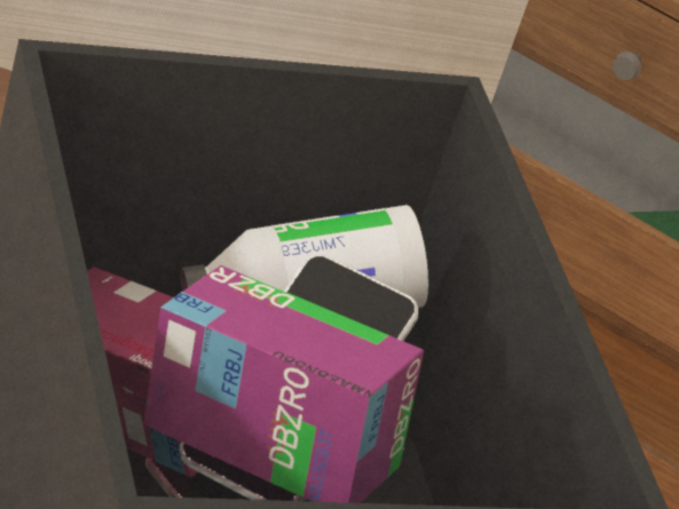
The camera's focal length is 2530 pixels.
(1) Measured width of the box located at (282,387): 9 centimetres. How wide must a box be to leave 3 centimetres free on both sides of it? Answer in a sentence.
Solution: That would be 15 centimetres.
